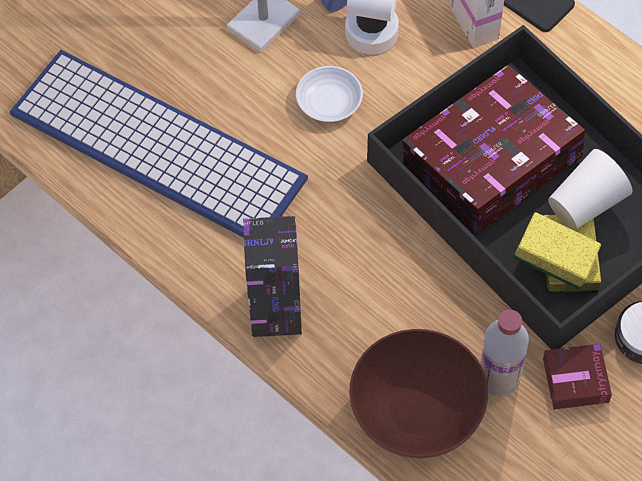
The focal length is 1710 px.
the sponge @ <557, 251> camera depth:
2.32 m
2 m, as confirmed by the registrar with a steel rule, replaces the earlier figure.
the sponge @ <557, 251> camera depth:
2 m
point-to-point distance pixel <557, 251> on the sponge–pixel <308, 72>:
0.41 m
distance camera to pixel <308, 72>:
2.18 m
